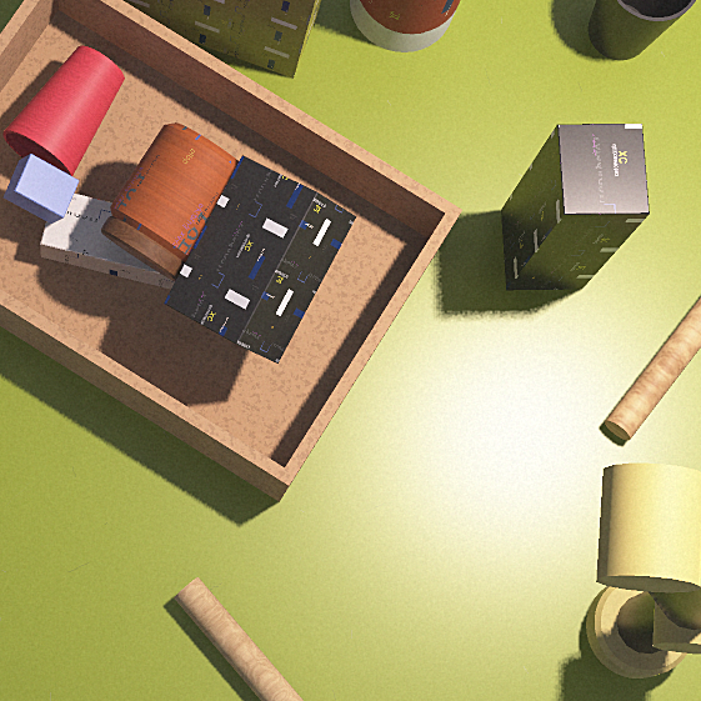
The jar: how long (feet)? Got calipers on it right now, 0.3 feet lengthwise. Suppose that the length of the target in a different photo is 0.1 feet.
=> Based on your figure, 0.3 feet.
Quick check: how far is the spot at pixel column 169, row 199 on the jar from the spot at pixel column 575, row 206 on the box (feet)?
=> Straight line: 0.9 feet.
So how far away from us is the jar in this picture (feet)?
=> The camera is 4.5 feet from the jar.
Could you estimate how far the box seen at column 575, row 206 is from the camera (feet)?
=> The depth is 4.3 feet.
